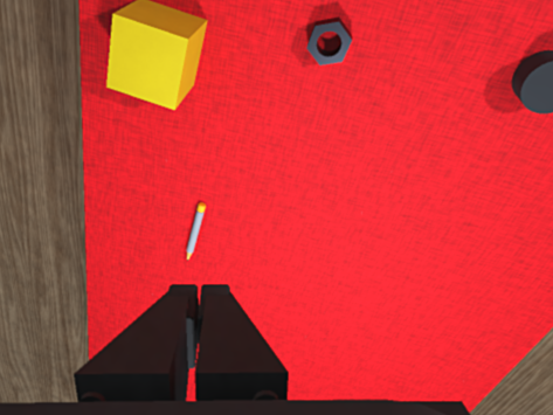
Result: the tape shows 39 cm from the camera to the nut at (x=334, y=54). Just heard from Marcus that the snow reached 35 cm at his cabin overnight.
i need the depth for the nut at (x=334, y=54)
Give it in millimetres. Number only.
390
